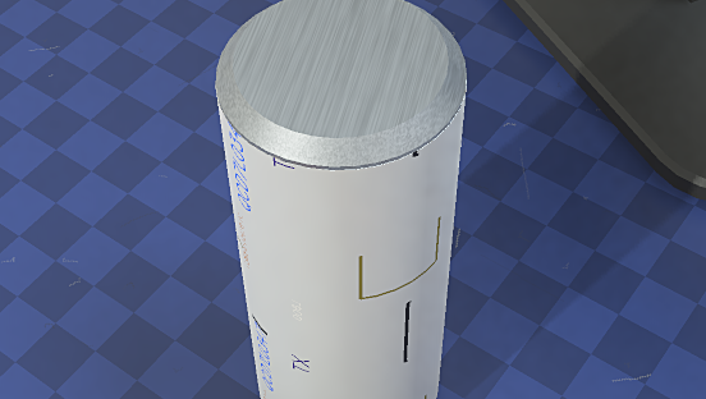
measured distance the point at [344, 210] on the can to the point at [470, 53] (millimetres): 209
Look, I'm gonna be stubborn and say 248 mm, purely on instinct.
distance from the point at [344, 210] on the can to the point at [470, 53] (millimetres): 209
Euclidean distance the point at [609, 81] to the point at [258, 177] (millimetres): 206
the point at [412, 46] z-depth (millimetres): 243
